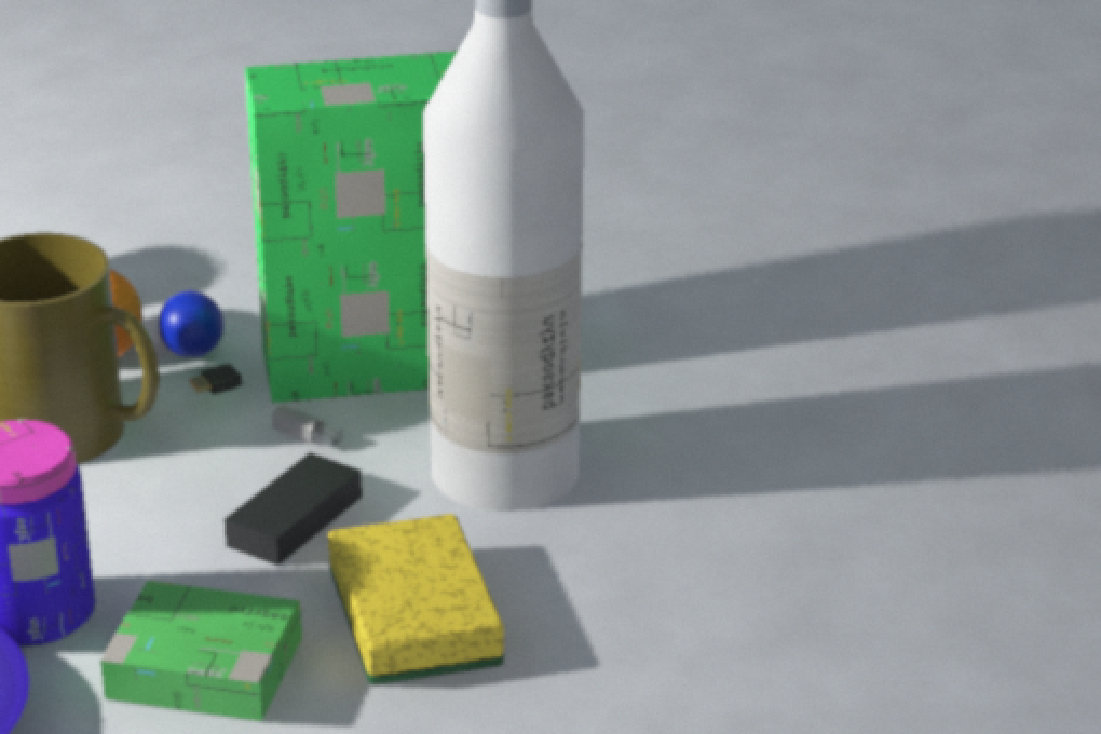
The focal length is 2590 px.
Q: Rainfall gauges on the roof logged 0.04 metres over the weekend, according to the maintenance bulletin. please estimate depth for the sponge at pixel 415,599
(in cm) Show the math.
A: Physical size ~ 7.9 cm
Endpoints: (343, 609), (486, 587)
Size in the image = sqrt((486 - 343)**2 + (609 - 587)**2) = 145 px
Distance = focal length * physical size / size in the image = 2590 * 7.9 / 145 = 141.1 cm
